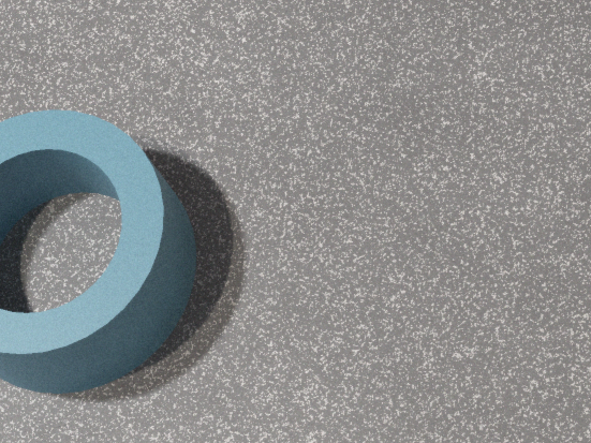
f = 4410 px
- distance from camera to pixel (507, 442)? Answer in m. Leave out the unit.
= 1.84
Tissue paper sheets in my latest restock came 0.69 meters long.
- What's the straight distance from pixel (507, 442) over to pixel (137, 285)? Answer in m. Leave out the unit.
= 0.17
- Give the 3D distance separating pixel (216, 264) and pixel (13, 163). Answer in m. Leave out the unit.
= 0.1
